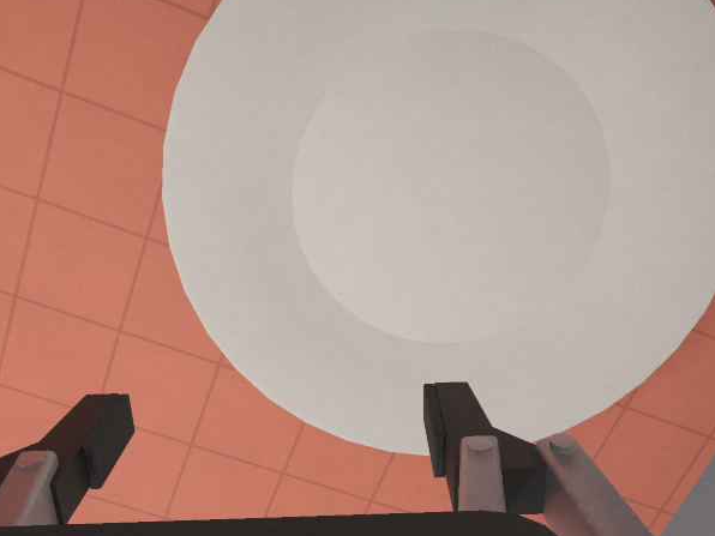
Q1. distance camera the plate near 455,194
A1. about 12.2 inches

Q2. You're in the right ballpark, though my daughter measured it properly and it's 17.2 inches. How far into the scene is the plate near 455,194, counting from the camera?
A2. 17.2 inches

